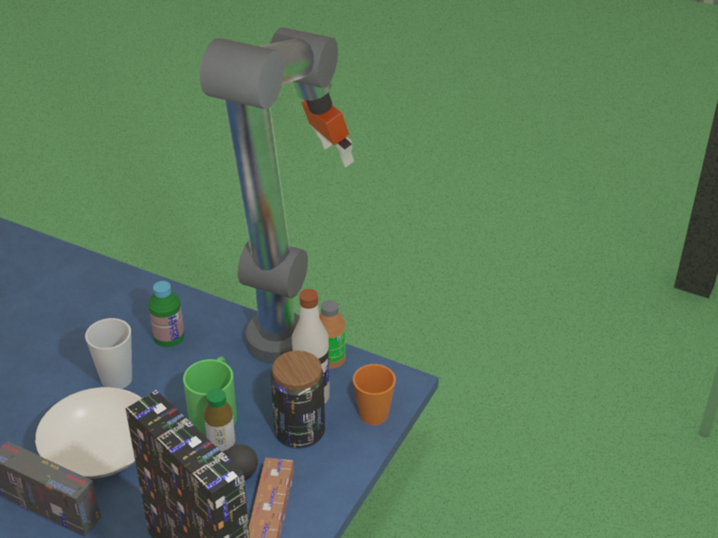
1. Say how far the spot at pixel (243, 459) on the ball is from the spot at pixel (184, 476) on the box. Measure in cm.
29 centimeters
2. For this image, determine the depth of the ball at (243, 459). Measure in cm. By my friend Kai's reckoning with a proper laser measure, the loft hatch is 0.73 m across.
183 centimeters
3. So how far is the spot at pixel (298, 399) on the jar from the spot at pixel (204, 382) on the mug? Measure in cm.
21 centimeters
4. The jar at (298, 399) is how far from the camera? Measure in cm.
184 centimeters
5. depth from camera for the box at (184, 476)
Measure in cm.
155 centimeters
